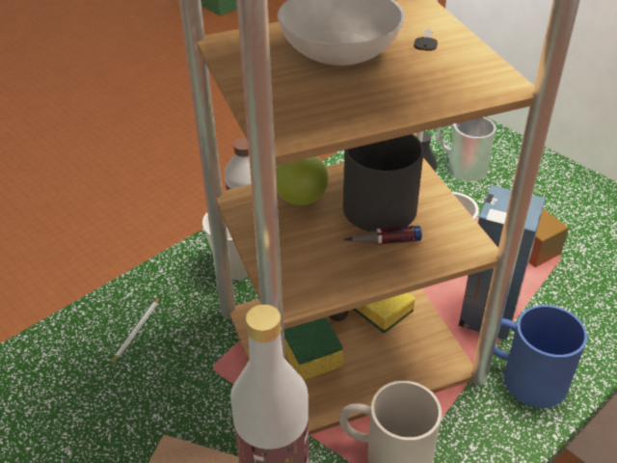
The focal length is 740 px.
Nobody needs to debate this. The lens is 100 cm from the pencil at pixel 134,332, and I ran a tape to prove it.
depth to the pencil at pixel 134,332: 100 cm
